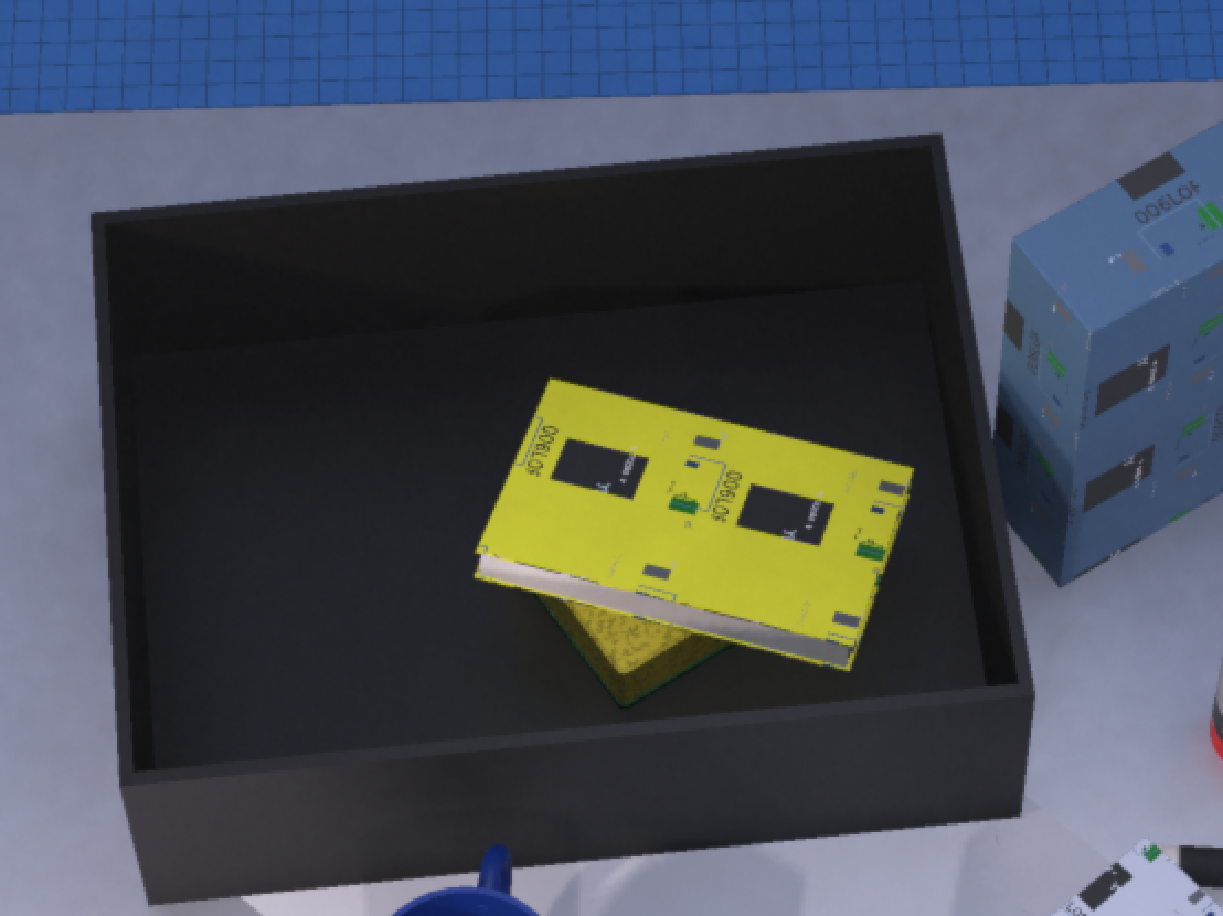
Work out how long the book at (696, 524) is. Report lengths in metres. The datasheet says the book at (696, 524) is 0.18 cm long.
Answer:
About 0.18 m, going by the photo. Is 0.18 cm a typo?
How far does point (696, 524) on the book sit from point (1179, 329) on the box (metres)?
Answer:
0.24 m
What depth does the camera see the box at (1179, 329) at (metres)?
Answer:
2.07 m
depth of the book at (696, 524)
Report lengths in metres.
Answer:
2.15 m
